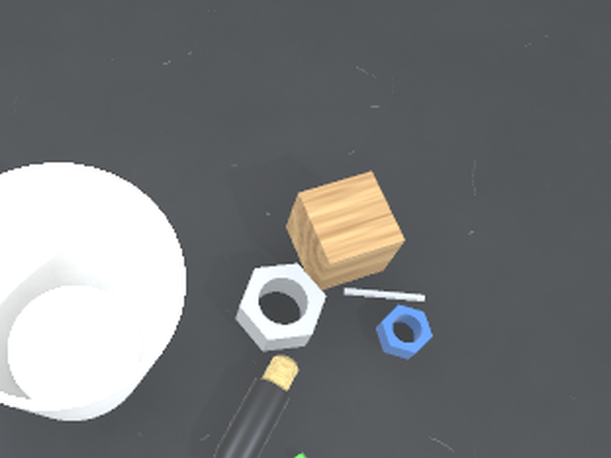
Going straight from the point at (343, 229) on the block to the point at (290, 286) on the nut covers 3.5 cm.
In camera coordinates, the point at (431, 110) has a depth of 40.9 cm.
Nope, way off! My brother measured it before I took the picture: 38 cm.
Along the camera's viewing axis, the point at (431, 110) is 38 cm out.
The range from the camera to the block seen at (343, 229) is 31 cm.
